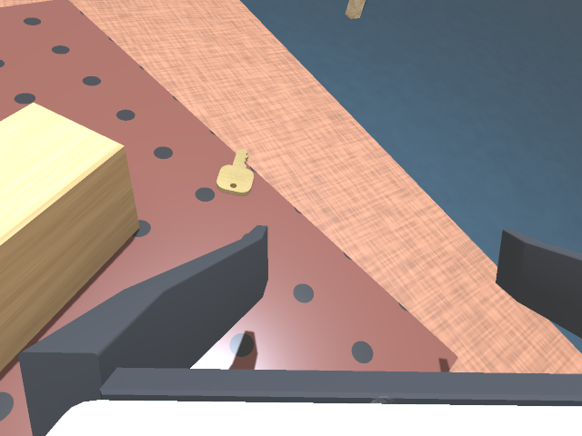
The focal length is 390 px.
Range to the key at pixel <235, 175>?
253 mm
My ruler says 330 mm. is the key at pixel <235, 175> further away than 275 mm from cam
Yes
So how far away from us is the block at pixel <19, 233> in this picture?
184 mm
